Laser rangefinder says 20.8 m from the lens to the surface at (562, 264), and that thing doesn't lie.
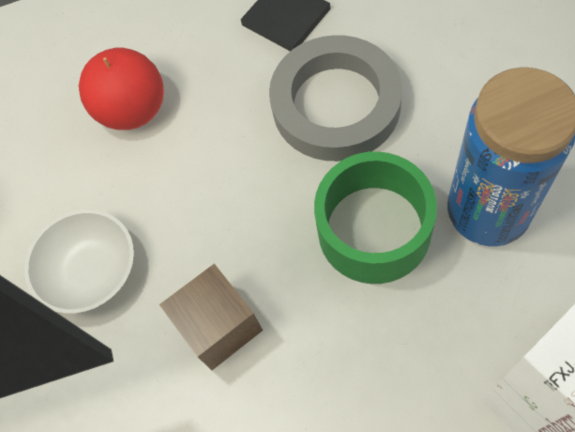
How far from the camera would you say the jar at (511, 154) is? 16.1 inches
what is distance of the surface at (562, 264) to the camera About 20.8 inches, going by the photo. Is 20.8 m a typo?
